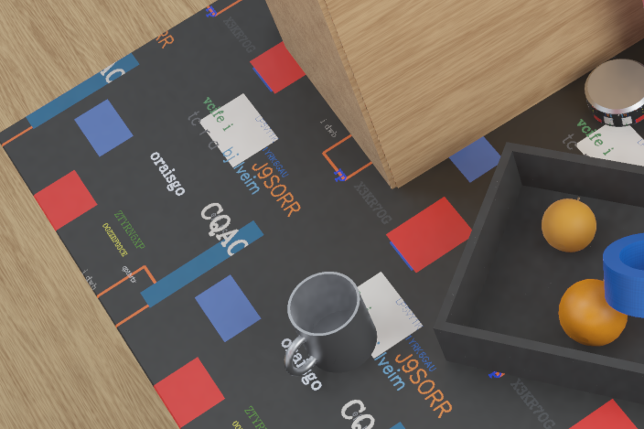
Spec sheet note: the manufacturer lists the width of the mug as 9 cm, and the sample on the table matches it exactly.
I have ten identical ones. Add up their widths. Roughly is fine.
90 cm

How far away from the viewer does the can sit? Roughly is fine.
207 cm

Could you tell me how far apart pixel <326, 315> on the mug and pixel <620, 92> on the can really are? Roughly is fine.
42 cm

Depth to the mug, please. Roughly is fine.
200 cm

